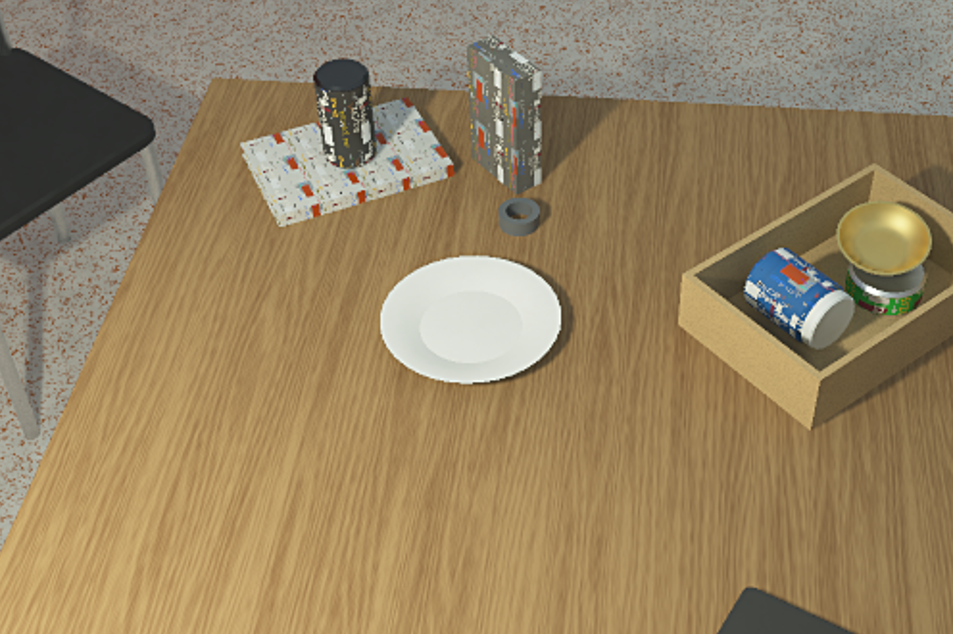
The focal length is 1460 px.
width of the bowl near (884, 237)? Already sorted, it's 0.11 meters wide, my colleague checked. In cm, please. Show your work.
Physical size = 11.0 cm (your figure)
No estimate is needed, so the answer is 11.0 cm.
